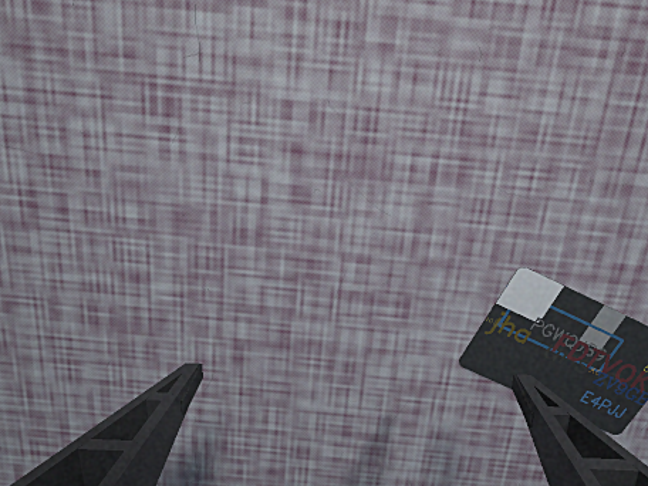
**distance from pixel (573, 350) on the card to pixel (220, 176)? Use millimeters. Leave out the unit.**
169

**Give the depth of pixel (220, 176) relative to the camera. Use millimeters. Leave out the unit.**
200

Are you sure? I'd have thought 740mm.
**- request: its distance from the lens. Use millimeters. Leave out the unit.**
200

